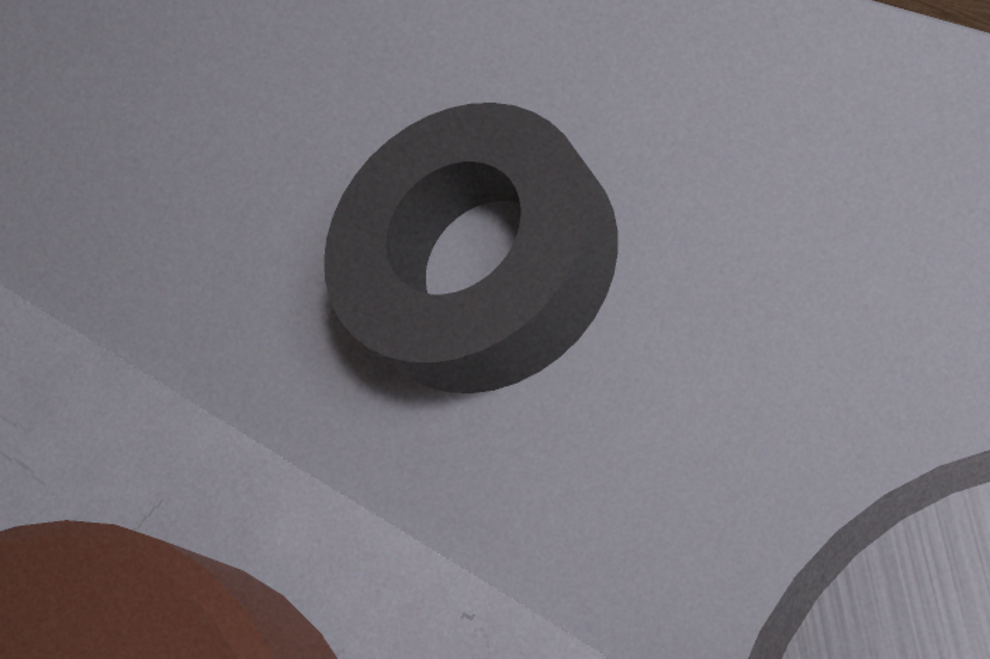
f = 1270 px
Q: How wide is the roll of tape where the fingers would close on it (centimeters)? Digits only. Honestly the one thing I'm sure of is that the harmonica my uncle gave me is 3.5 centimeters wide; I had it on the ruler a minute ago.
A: 6
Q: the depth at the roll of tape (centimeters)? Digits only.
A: 26.1
